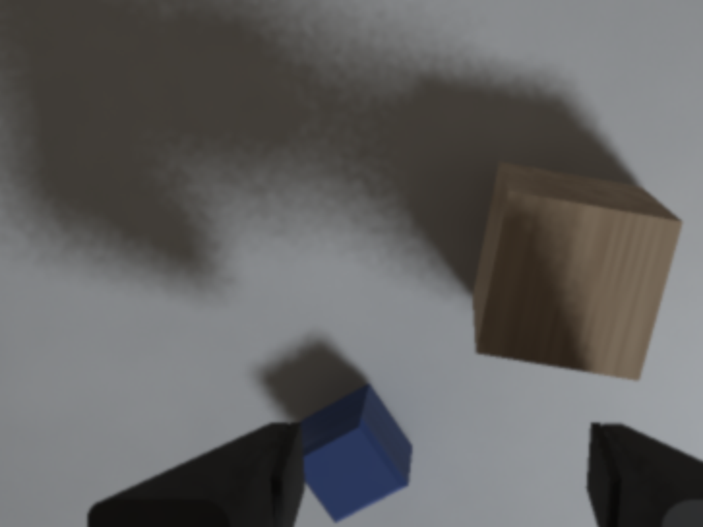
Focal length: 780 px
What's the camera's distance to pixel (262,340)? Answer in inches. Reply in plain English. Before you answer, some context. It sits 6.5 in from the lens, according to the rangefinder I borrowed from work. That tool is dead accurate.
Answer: From what you told me, 6.5 in.
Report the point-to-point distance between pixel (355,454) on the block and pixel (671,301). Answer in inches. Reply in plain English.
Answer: It comes to 2.8 in.
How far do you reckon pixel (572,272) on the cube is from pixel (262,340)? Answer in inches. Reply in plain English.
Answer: 2.8 in
